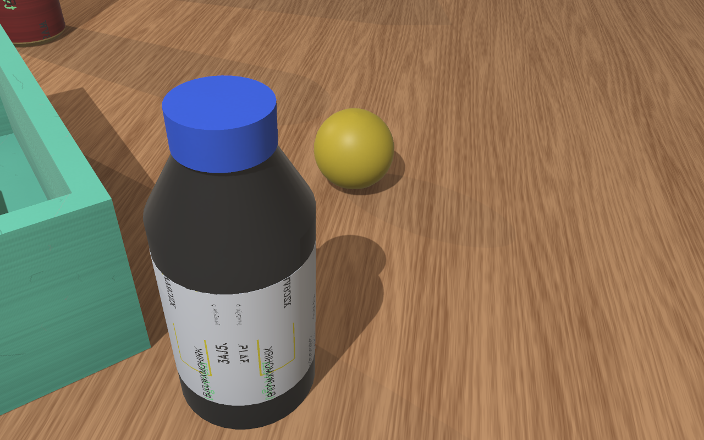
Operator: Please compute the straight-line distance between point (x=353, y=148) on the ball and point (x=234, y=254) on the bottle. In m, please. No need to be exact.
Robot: Approx. 0.15 m.
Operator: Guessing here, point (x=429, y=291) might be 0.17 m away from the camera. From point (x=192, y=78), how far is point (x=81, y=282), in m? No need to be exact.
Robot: Approx. 0.25 m.
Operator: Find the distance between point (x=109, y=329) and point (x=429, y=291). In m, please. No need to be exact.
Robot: Approx. 0.13 m.
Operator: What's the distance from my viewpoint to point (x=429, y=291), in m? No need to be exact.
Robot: Approx. 0.27 m.
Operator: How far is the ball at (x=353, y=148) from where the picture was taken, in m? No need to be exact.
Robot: Approx. 0.3 m.
